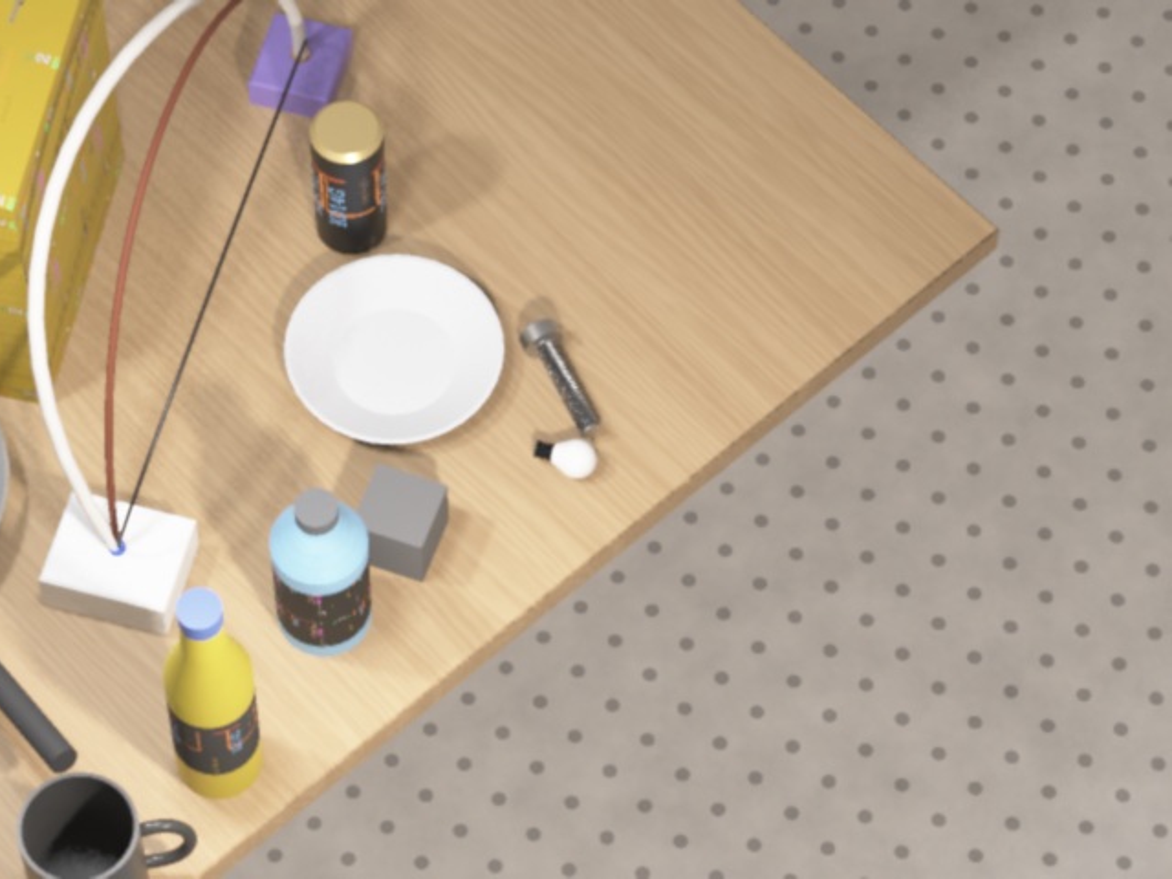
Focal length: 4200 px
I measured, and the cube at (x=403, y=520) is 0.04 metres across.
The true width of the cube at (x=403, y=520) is 0.04 metres.
